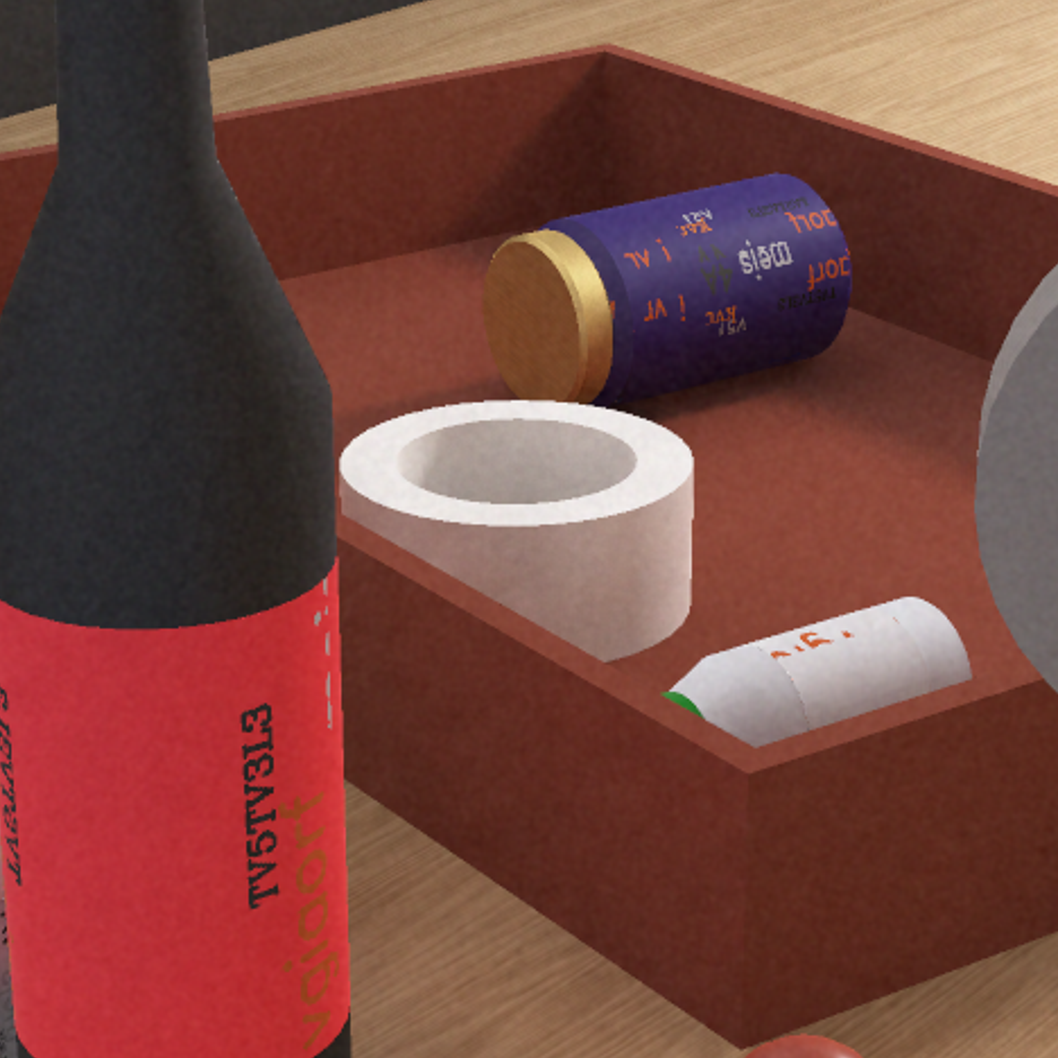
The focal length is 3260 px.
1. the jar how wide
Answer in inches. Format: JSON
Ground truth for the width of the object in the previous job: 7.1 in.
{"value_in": 2.7}
